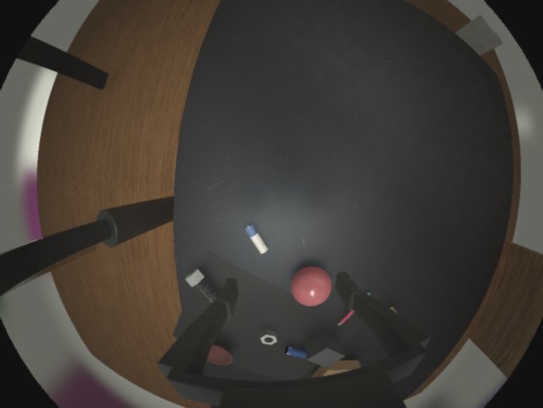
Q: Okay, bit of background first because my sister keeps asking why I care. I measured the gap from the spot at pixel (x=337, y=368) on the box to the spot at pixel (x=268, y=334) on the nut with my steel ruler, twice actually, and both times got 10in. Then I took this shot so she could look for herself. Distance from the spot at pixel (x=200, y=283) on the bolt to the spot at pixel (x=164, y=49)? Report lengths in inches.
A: 82.4in.
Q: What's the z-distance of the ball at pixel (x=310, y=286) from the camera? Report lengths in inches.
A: 10.6in.
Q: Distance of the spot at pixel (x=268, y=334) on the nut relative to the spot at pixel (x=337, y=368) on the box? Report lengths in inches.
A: 10in.
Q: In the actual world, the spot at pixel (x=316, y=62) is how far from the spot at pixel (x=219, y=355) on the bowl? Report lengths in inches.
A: 29.8in.
